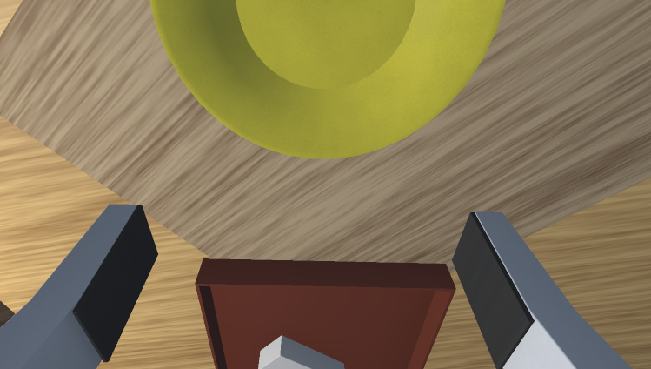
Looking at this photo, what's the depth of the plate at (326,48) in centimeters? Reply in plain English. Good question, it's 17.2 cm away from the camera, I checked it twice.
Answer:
From what you told me, 17.2 cm.
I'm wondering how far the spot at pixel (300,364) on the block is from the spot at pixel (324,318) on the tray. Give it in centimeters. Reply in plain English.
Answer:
It comes to 4.7 cm.
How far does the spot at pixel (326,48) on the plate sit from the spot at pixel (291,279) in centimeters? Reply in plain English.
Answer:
I get 15.7 cm.
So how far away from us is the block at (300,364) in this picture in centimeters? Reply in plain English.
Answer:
The camera is 31.2 cm from the block at (300,364).
